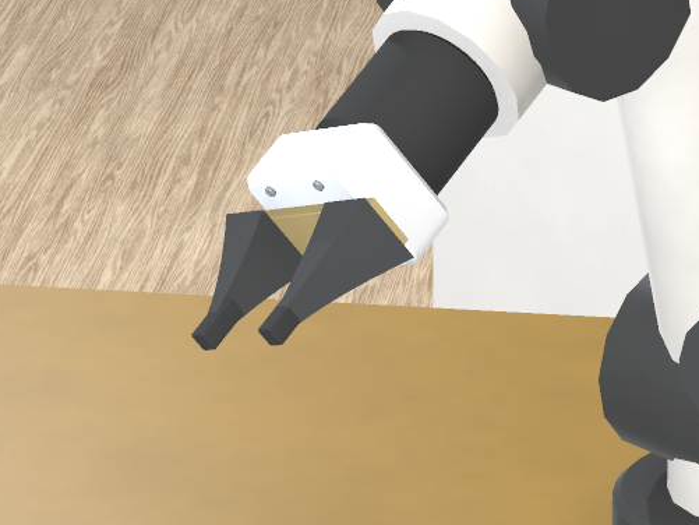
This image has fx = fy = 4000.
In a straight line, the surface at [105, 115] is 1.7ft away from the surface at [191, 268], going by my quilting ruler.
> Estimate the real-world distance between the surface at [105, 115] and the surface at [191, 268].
1.7ft
